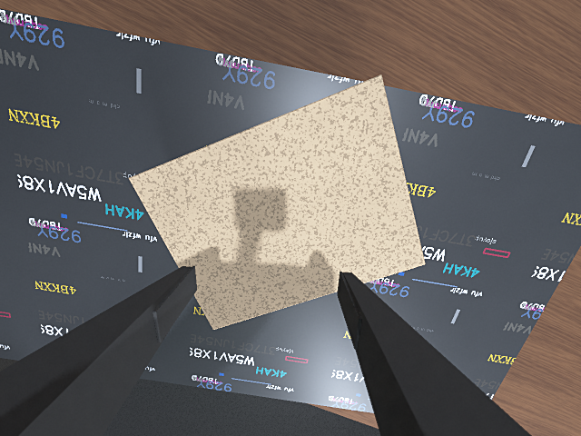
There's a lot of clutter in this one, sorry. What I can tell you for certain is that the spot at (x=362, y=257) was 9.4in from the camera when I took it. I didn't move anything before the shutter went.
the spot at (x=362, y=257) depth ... 9.4in
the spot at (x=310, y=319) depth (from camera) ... 14.1in
